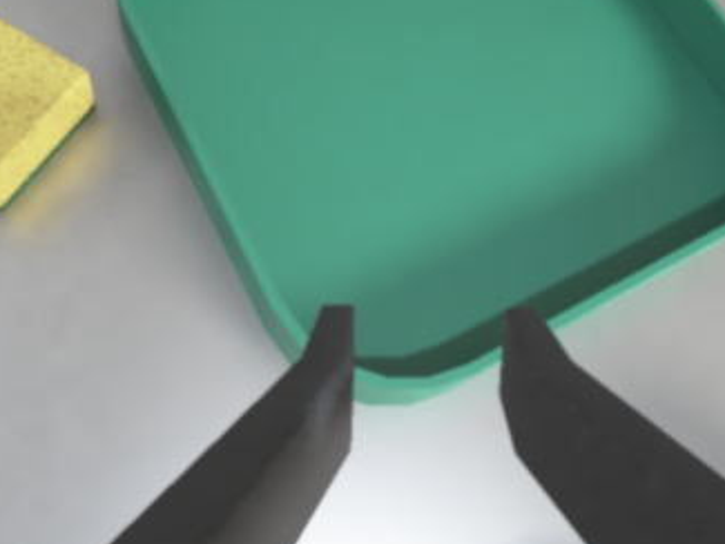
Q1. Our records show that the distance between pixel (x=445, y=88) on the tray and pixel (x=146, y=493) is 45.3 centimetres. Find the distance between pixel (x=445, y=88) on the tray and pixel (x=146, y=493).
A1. 45.3 centimetres

